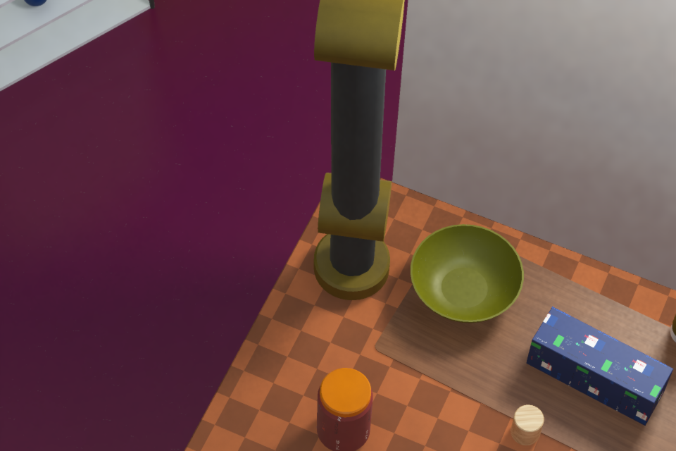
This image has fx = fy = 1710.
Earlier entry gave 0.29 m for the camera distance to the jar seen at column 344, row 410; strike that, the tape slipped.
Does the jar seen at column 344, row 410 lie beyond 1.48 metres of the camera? yes
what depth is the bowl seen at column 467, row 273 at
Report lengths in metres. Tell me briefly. Depth: 2.69 metres.
